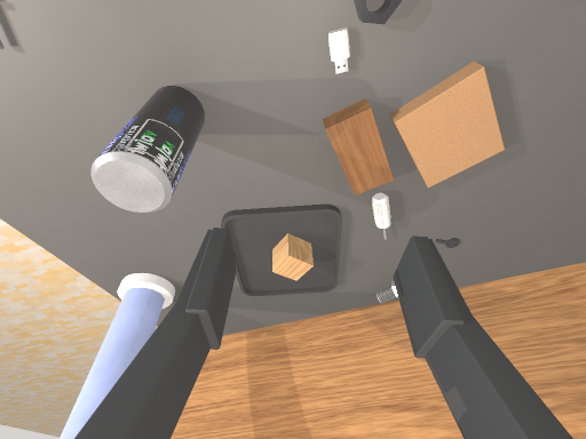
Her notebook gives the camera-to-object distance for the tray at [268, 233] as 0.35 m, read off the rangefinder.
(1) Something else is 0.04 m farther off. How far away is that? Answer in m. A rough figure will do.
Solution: 0.39 m
